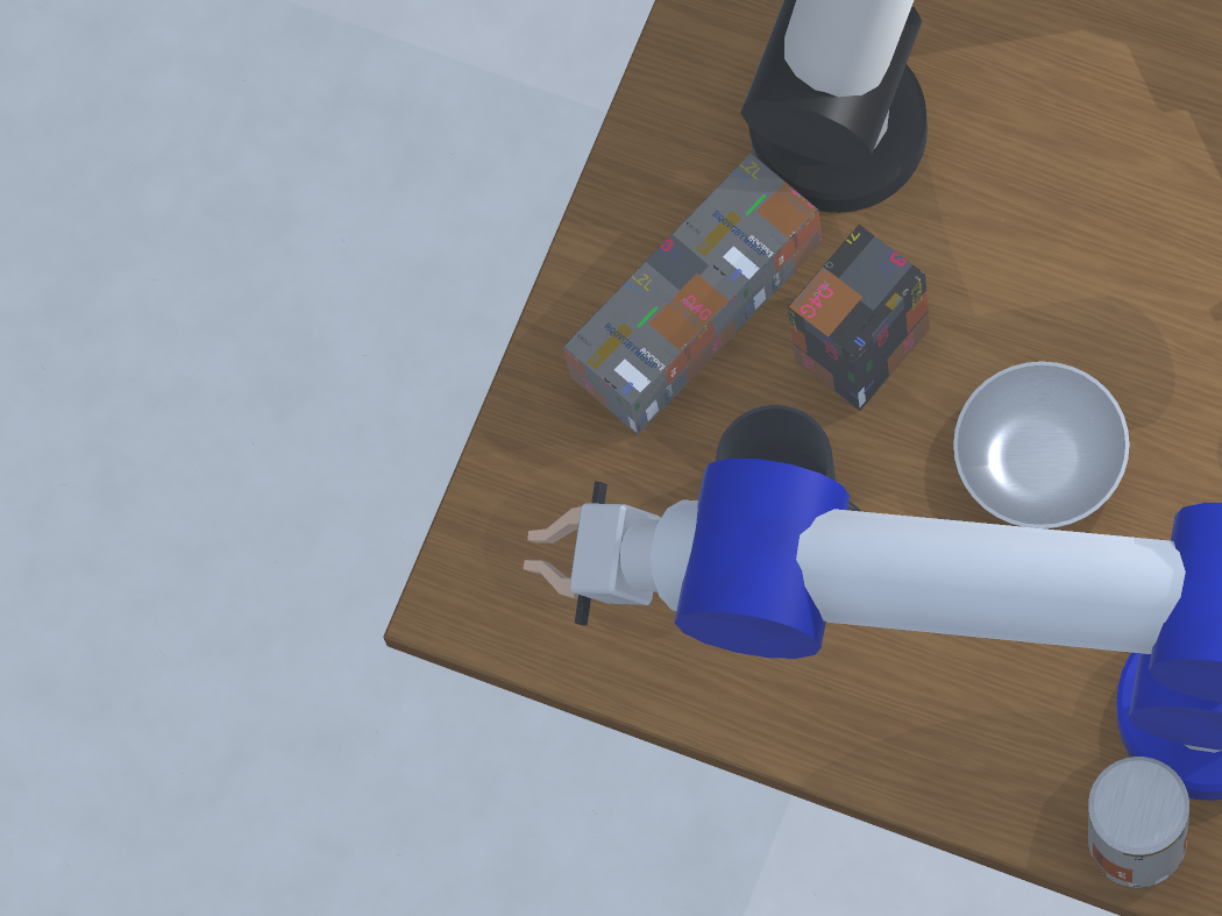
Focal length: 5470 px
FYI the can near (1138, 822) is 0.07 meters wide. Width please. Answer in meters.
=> 0.07
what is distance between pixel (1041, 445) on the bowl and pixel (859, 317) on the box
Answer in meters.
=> 0.19
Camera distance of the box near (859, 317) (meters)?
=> 3.99
